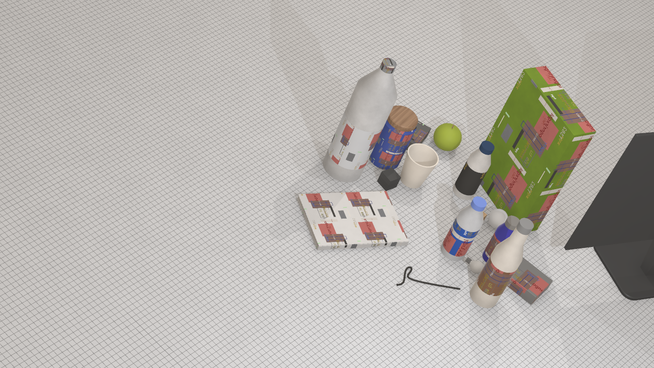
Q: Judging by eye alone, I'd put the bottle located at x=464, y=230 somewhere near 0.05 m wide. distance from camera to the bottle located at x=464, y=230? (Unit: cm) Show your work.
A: Real size ≈ 5.4 cm
Edges: (453, 222), (476, 234)
Size in the image = √((476 - 453)² + (234 - 222)²) = 26 px
Focal length ≈ 1550 px
Distance from the camera = focal length · real size / size in the image = 1550 · 5.4 / 26 = 321.9 cm
